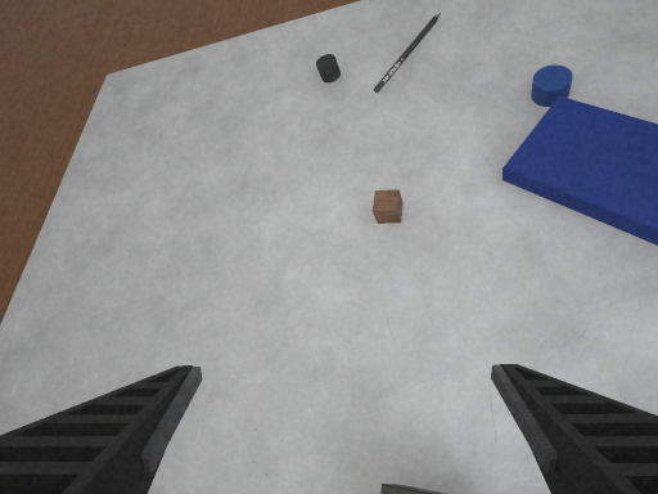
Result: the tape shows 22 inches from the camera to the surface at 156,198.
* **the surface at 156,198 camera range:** 22 inches.
